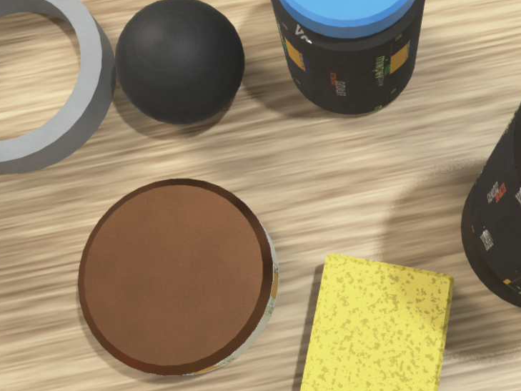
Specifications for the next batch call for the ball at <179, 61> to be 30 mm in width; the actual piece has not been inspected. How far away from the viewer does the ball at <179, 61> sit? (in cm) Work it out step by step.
Real span ≈ 5.7 cm
Edge pixels: (122, 89), (236, 32)
Apparent span = √((236 - 122)² + (89 - 32)²) = 127 px
Focal length ≈ 840 px
Depth = focal length · real span / apparent span = 840 · 5.7 / 127 = 37.7 cm
